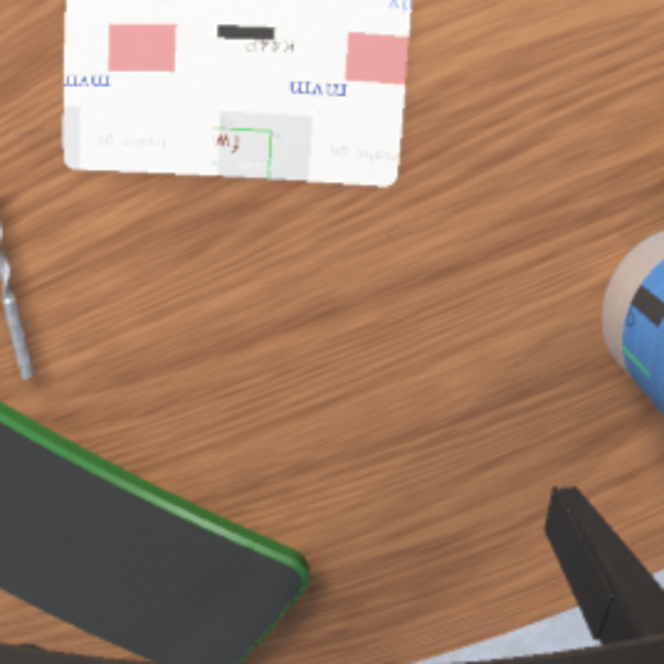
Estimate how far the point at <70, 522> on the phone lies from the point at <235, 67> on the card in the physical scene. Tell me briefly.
Close to 14 cm.
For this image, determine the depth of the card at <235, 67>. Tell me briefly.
It's roughly 15 cm from the lens.
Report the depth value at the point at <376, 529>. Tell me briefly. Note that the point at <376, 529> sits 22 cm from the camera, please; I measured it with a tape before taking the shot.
It's 22 cm away.
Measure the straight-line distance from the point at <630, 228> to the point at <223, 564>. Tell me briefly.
I get 17 cm.
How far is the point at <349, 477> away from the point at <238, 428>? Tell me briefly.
It comes to 4 cm.
